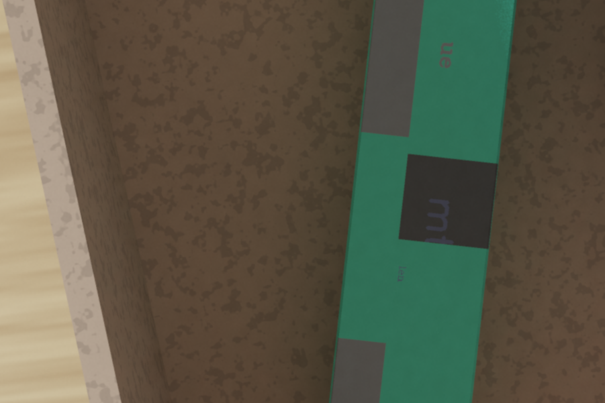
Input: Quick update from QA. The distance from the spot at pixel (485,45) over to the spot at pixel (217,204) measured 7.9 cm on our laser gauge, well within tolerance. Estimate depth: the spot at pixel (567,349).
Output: Roughly 48.8 cm.
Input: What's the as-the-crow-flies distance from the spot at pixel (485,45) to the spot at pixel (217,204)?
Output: 7.9 cm.
